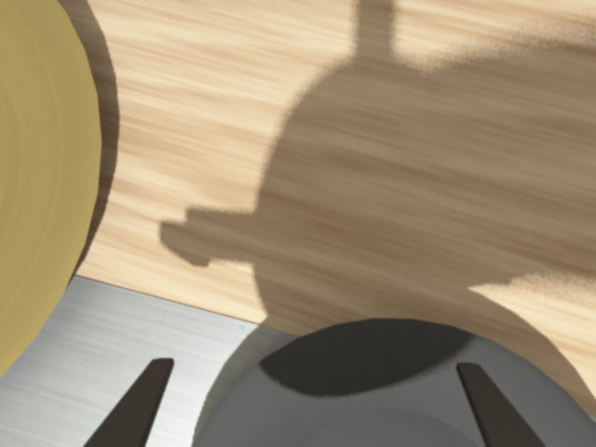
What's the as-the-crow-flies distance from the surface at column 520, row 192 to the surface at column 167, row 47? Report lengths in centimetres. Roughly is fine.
17
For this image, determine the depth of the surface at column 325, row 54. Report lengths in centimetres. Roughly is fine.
19
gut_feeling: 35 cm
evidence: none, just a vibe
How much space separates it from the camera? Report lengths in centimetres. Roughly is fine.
19
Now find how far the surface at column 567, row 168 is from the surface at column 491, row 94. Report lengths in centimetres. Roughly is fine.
4
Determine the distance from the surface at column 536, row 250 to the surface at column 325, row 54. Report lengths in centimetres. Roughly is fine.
12
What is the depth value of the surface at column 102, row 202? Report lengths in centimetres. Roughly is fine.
19
